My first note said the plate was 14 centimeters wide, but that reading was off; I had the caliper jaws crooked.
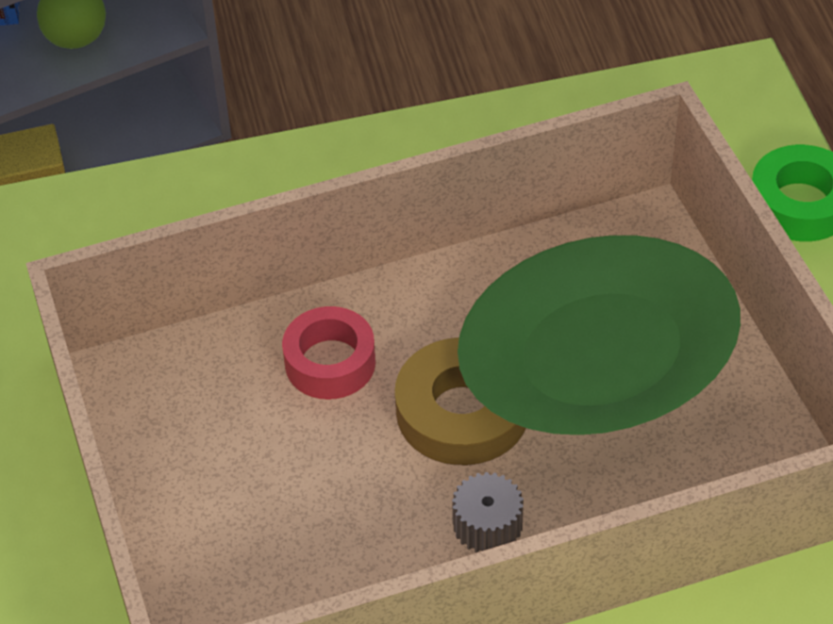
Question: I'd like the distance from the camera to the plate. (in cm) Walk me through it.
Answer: True size ≈ 14.7 cm
Edge pixels: (460, 365), (739, 303)
Size in pixels = √((739 - 460)² + (365 - 303)²) = 286 px
Focal length ≈ 1950 px
Distance from the camera = focal length × true size / size in pixels = 1950 × 14.7 / 286 = 100.2 cm
